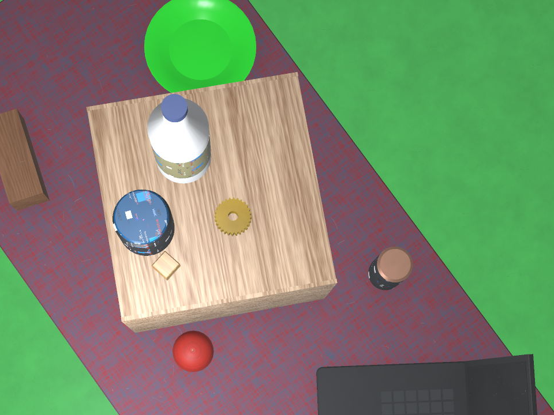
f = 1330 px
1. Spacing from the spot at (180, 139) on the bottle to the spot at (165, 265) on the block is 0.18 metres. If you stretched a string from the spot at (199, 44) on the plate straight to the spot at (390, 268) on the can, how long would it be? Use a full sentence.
The direct distance between the spot at (199, 44) on the plate and the spot at (390, 268) on the can works out to 0.37 metres.
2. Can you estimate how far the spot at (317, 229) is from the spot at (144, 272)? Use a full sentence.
Taking depth into account, the spot at (144, 272) and the spot at (317, 229) are 0.18 metres apart.
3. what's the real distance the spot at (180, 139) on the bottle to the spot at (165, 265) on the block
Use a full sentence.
The distance from the spot at (180, 139) on the bottle to the spot at (165, 265) on the block is 0.18 metres.
